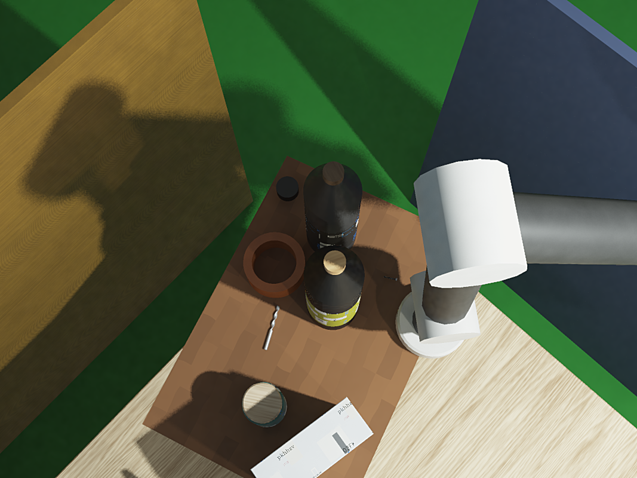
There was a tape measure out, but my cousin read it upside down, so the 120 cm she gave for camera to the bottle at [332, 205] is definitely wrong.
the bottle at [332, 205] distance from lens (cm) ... 110
